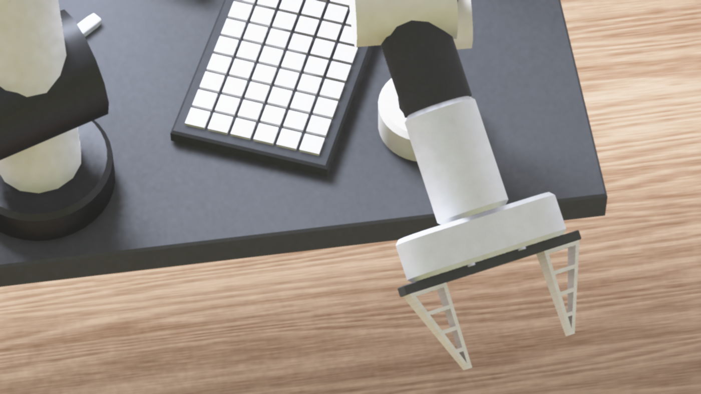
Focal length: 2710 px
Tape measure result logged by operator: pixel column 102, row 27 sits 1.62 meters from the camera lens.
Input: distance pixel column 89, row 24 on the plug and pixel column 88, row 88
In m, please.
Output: 0.16
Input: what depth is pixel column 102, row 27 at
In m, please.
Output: 1.62
